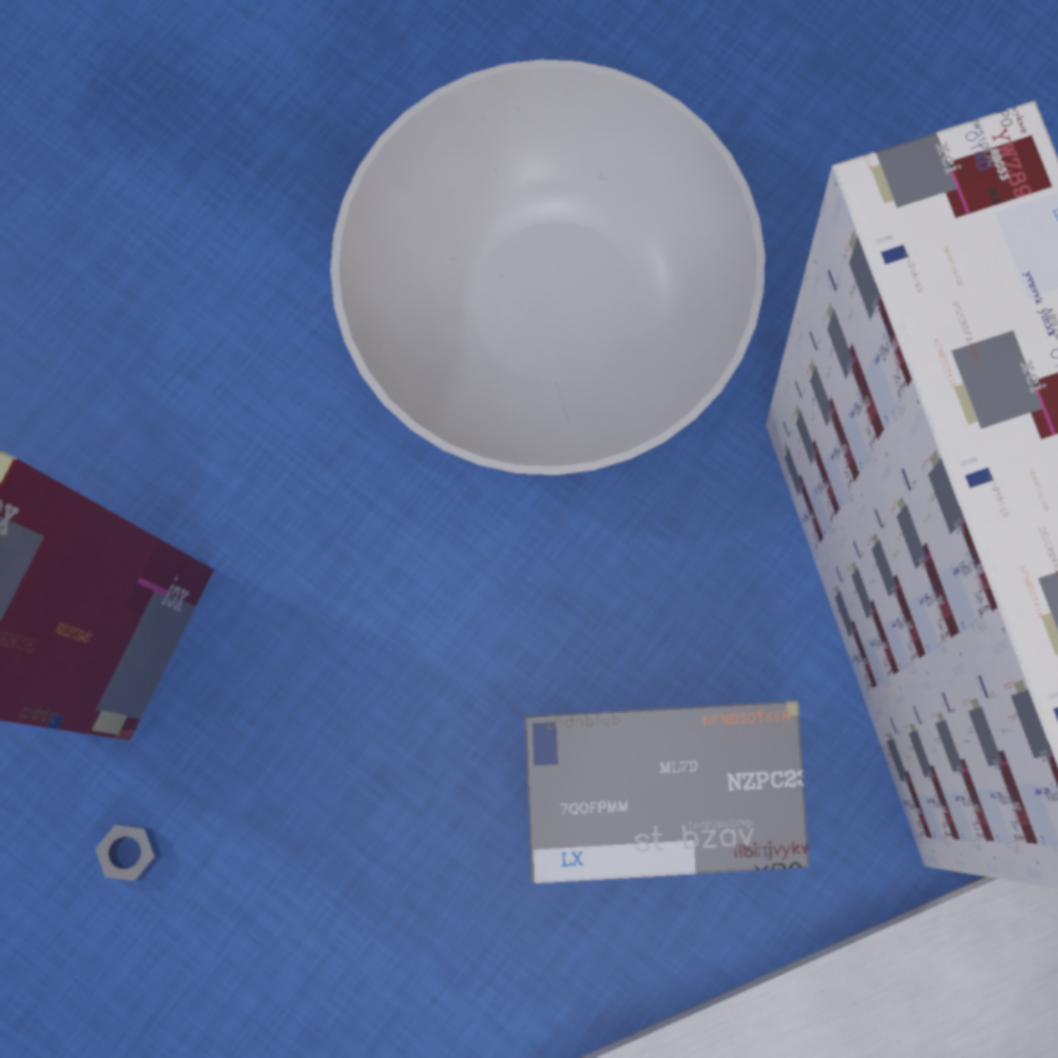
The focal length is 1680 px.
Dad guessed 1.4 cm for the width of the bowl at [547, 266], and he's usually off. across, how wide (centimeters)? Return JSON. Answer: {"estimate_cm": 16.2}
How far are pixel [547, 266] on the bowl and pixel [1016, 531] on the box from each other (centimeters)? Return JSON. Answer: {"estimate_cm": 33.5}
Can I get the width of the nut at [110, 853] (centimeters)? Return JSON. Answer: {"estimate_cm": 2.4}
